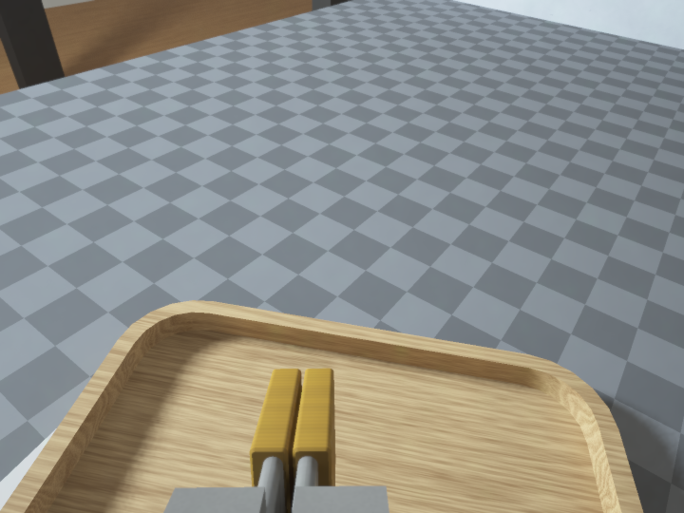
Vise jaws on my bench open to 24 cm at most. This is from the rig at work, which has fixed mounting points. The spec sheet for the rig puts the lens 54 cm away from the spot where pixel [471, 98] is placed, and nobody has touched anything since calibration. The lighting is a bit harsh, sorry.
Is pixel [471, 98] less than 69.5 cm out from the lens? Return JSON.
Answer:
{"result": true}
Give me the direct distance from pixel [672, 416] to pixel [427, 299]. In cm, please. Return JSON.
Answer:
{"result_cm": 13.3}
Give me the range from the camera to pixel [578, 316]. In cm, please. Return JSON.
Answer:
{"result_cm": 28.7}
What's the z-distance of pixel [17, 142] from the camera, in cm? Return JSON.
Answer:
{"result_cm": 40.4}
